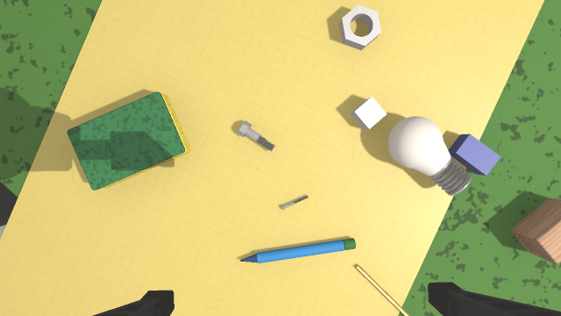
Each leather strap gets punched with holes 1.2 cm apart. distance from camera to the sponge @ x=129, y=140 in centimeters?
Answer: 33.7 cm
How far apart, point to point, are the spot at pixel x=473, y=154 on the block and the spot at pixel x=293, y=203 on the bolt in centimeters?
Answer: 16.6 cm
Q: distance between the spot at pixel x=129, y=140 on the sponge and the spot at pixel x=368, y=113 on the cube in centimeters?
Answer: 21.1 cm
